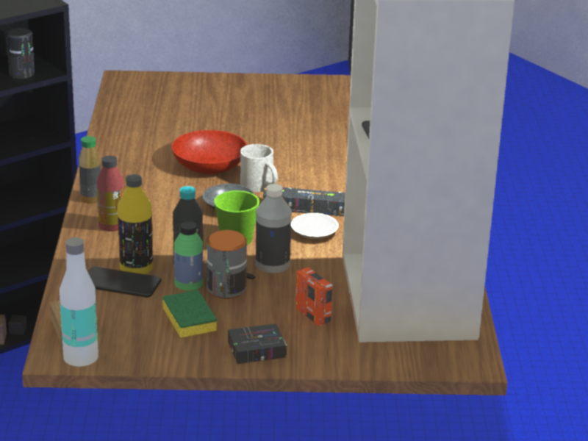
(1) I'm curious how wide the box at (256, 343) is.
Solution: In reality, the box at (256, 343) is 0.1 m wide.
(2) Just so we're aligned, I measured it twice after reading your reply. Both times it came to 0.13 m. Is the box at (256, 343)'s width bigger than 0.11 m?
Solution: yes
